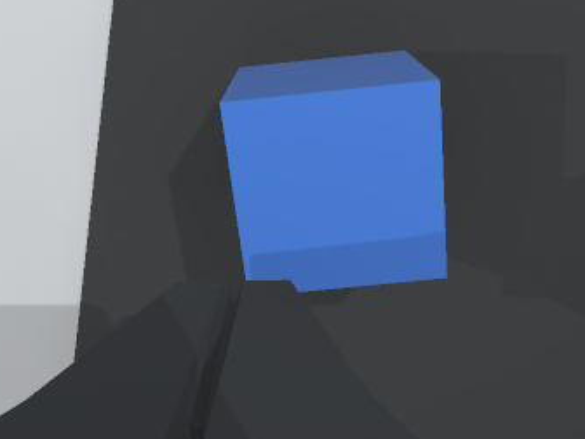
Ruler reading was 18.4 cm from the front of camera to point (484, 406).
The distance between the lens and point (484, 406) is 18.4 cm.
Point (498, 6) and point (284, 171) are 6.8 cm apart.
